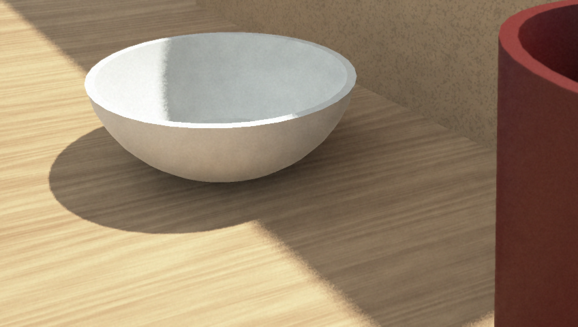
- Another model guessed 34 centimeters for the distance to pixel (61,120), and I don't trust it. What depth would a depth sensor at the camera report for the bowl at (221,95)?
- 26.9 centimeters
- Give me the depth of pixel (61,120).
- 27.2 centimeters
